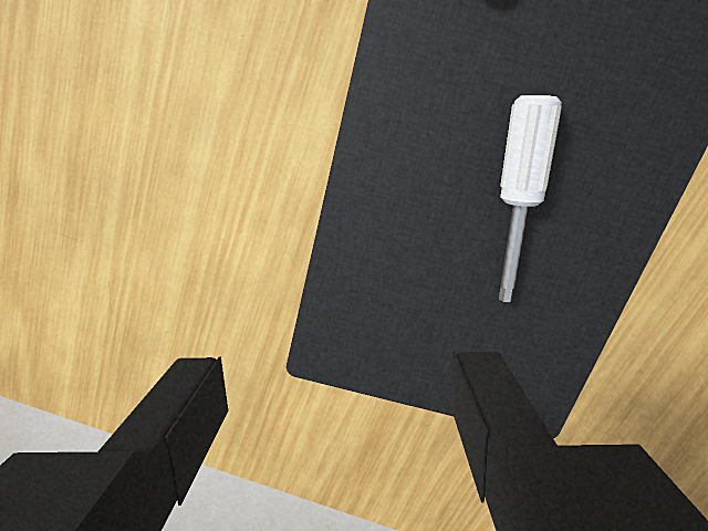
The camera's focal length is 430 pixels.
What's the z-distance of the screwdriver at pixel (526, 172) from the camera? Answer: 25.1 centimeters
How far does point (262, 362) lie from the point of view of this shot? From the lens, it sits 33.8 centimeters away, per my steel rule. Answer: 33.8 centimeters
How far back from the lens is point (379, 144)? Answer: 27.7 centimeters
